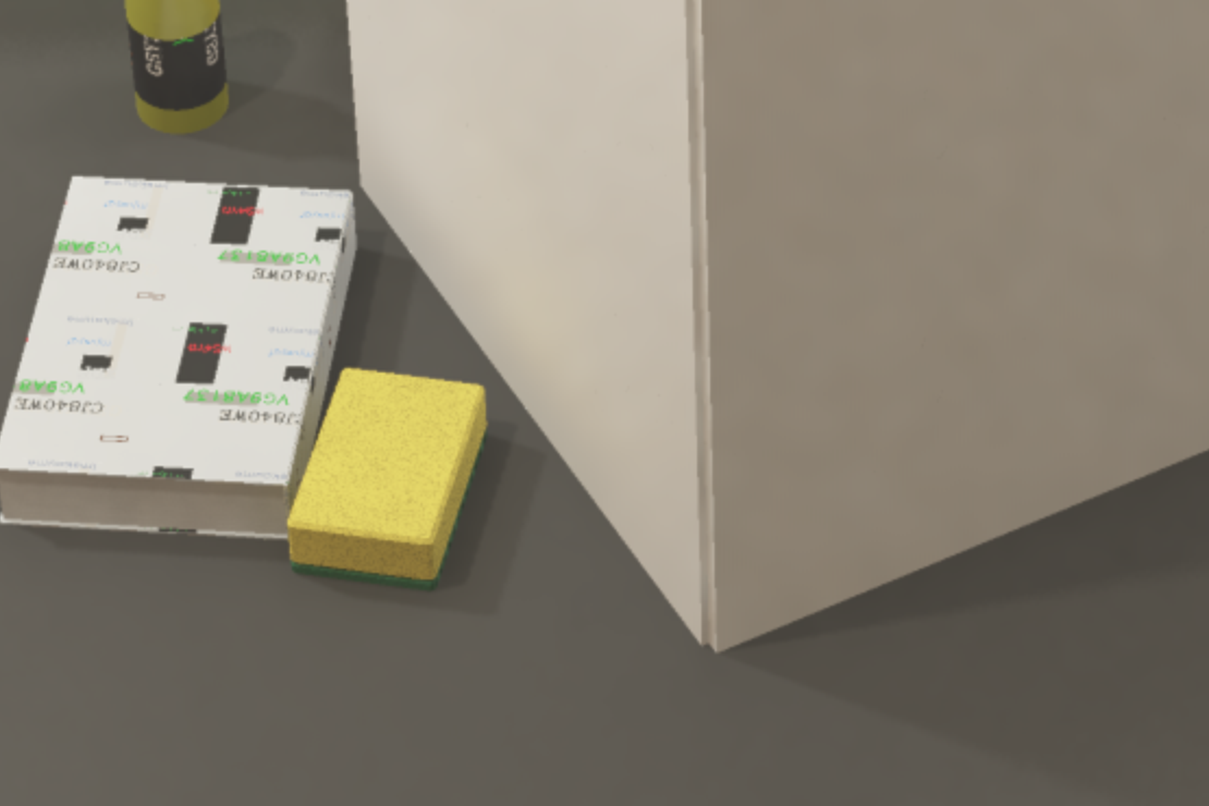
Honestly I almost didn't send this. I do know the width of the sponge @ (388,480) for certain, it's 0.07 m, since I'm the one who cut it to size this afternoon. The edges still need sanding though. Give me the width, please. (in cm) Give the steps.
Physical size = 7.0 cm (from the question)
Answer: 7.0 cm
